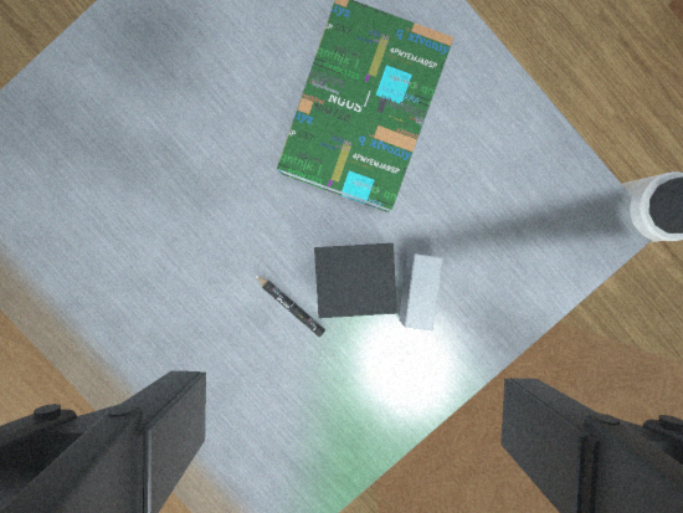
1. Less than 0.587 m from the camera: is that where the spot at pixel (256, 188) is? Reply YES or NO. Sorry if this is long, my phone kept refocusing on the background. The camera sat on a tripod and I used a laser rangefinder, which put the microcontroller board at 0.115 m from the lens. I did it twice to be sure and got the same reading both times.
YES.
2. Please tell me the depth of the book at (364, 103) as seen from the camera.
0.459 m.
